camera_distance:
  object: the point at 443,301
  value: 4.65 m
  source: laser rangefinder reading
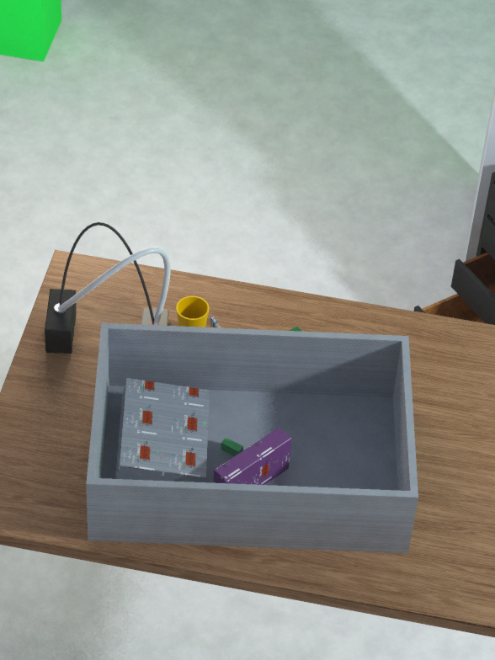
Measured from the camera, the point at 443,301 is 4.65 m away.
